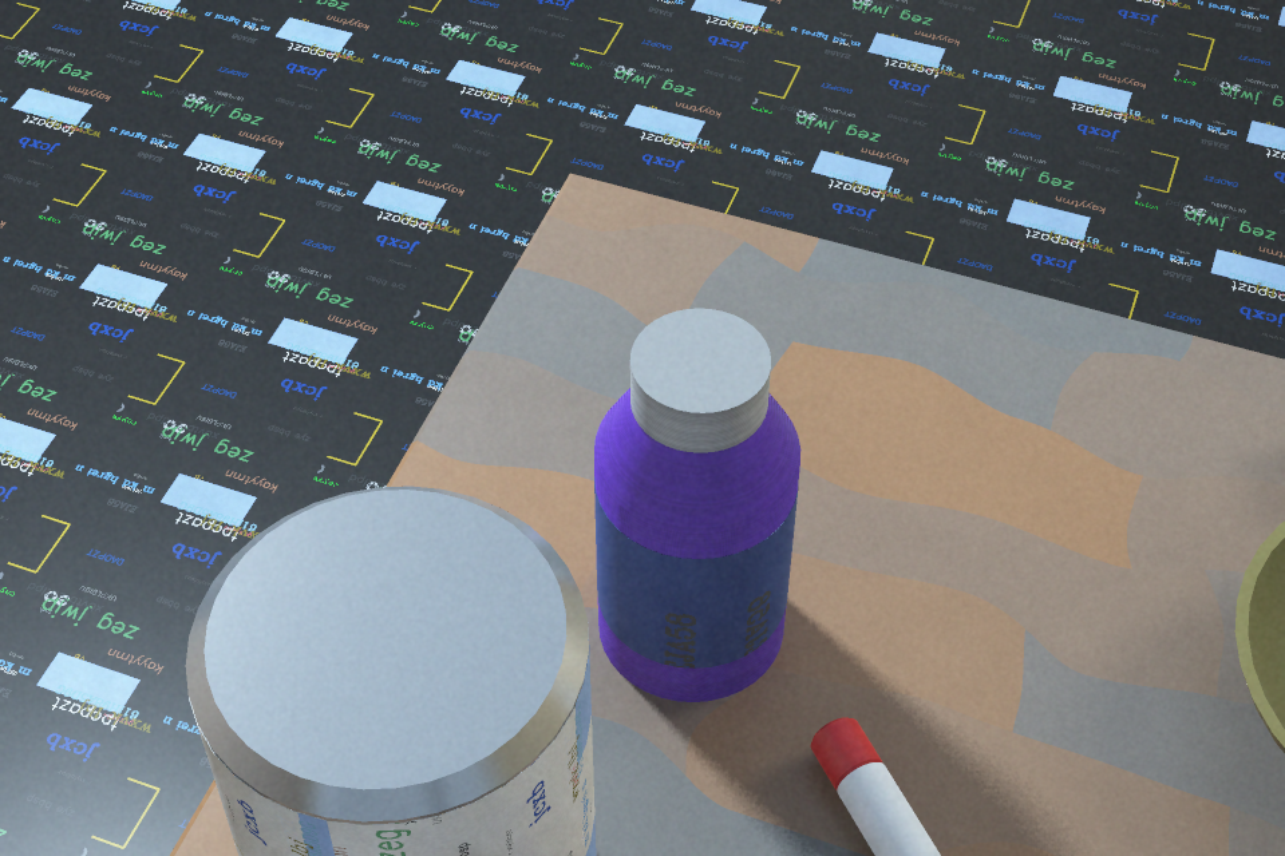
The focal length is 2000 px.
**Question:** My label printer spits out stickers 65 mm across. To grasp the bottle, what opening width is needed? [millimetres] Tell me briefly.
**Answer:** The physical width of the bottle comes out to 44 mm.

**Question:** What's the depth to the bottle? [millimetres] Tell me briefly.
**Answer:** Seen from the camera, the bottle lies at a depth of 431 mm.

